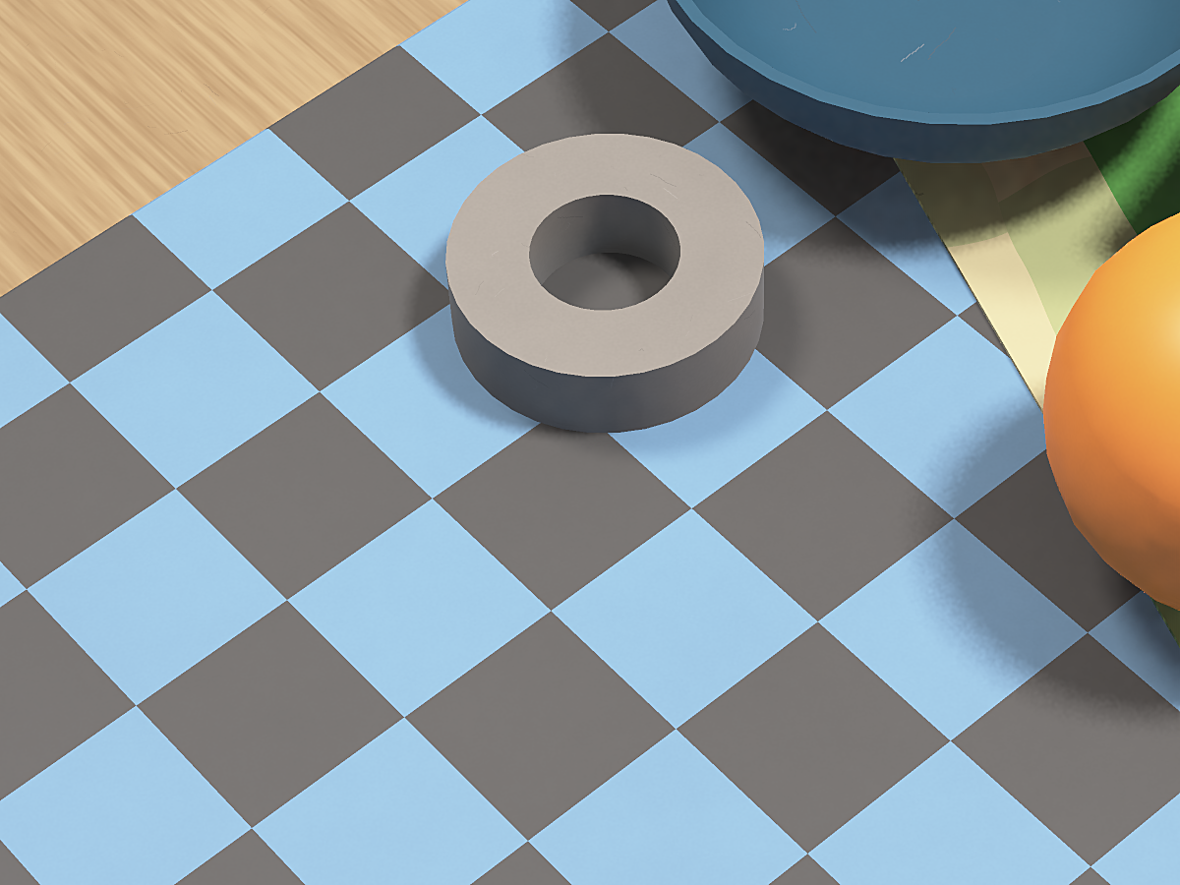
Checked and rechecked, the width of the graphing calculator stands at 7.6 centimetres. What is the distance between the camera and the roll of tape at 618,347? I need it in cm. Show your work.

Physical size: about 6.6 cm
Opposite edges: (447, 283), (763, 283)
Size in pixels = 763 - 447 = 316 px
Focal length: about 3500 px
Distance = focal length * physical size / size in pixels = 3500 * 6.6 / 316 = 73.1 cm
